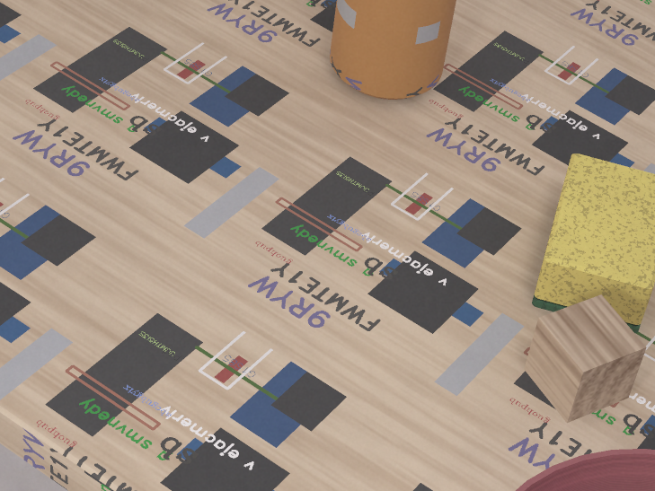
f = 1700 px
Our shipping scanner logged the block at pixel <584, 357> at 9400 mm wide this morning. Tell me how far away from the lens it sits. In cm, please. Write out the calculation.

9400 mm can't be right, so I'll go by the picture.
Physical size: about 5.8 cm
Edge pixels: (541, 391), (625, 324)
Size in pixels = sqrt((625 - 541)^2 + (391 - 324)^2) = 107 px
Distance = focal length * physical size / size in pixels = 1700 * 5.8 / 107 = 92.1 cm
